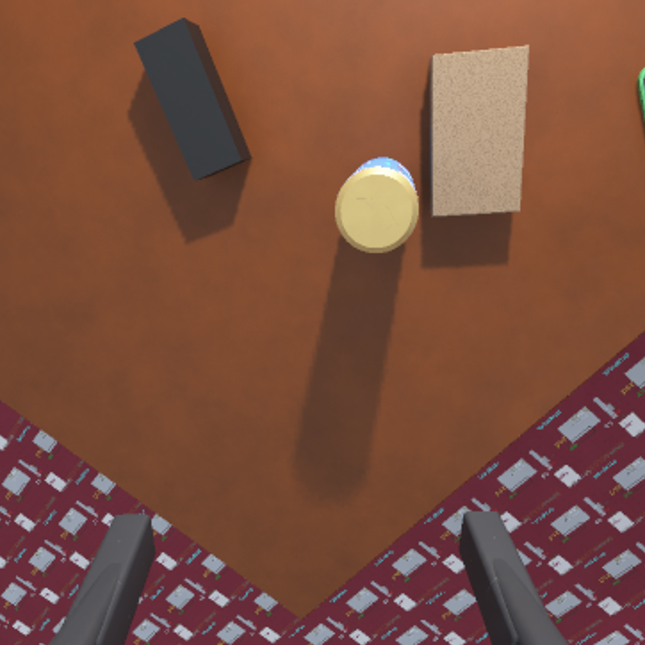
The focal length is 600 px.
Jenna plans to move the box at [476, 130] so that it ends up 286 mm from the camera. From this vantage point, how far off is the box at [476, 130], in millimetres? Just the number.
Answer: 462
